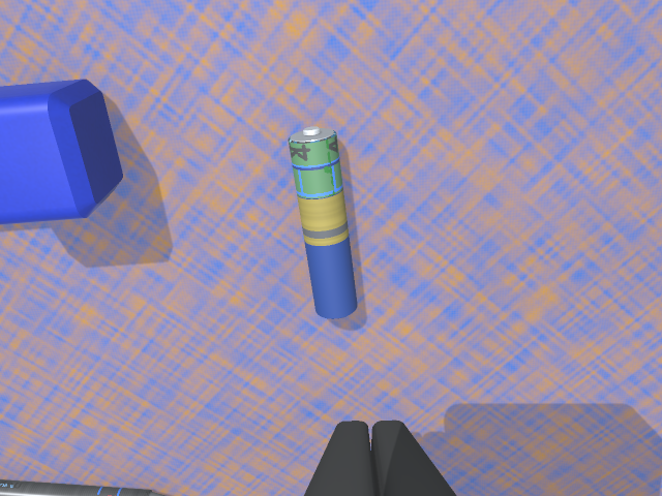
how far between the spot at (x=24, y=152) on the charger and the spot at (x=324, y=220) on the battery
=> 6 centimetres.
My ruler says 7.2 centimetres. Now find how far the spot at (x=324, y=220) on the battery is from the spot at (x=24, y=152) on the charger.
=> 7.2 centimetres.
